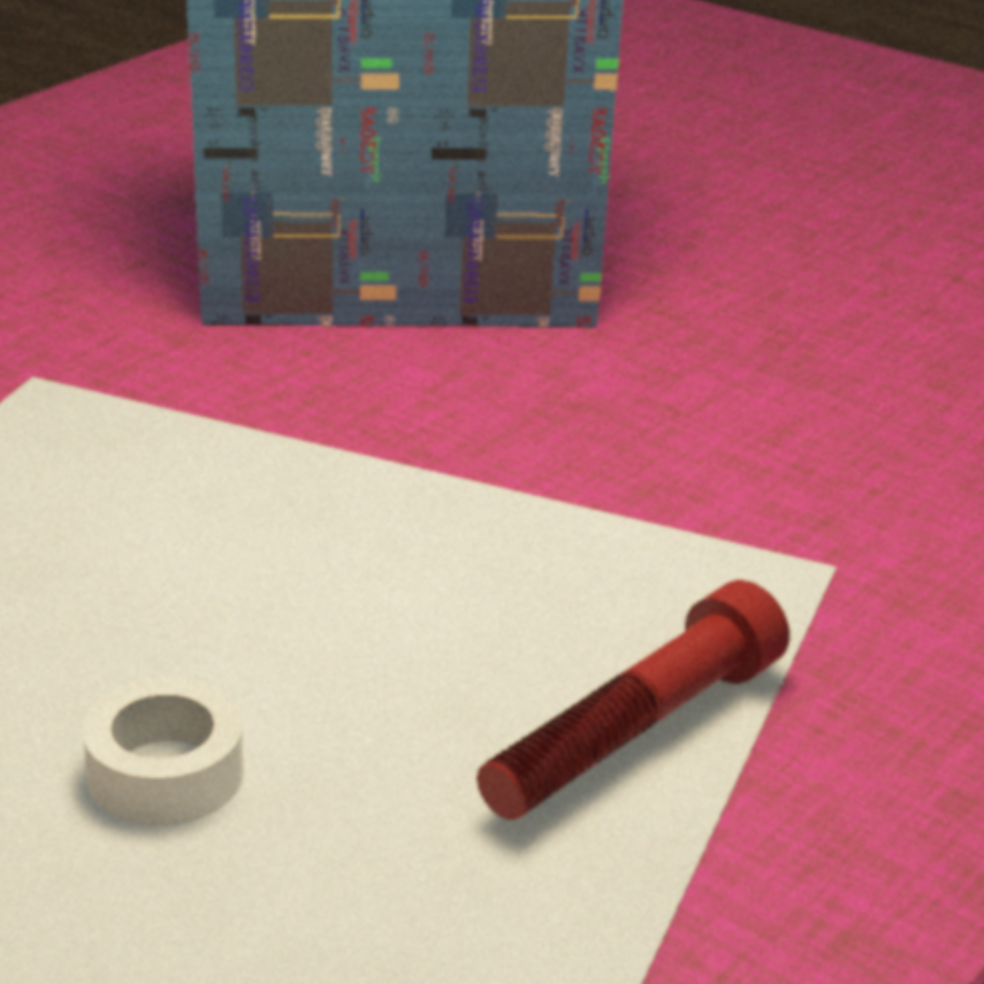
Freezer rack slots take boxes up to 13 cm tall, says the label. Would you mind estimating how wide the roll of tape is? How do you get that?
Depth ≈ 60.1 cm
Opposite edges: (86, 754), (242, 748)
Span in the image = √((242 − 86)² + (754 − 748)²) = 156 px
Focal length ≈ 1980 px
True span = depth × span in the image ÷ focal length = 60.1 × 156 ÷ 1980 = 4.7 cm
